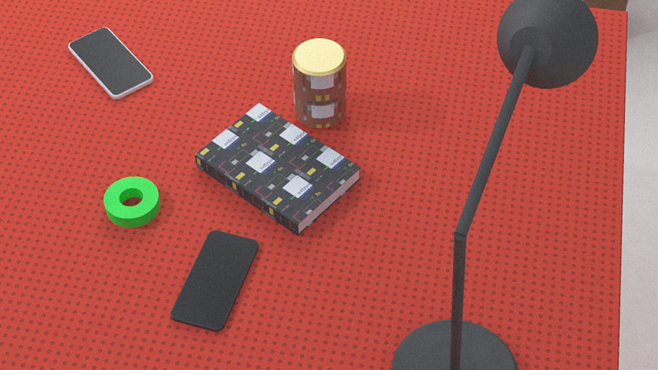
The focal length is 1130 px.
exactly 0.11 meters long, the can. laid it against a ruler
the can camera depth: 1.33 meters
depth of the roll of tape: 1.29 meters
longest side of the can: 0.11 meters
